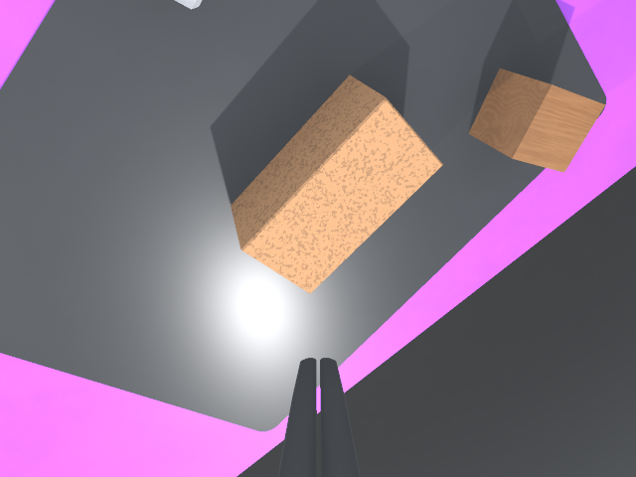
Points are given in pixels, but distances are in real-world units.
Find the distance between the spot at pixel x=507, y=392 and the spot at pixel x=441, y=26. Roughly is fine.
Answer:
172 cm
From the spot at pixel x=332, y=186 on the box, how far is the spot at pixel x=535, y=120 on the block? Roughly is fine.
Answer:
11 cm
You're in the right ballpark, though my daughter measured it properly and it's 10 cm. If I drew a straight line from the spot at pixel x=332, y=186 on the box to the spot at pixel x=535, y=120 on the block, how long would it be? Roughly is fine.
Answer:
10 cm
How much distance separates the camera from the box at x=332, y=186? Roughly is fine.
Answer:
18 cm
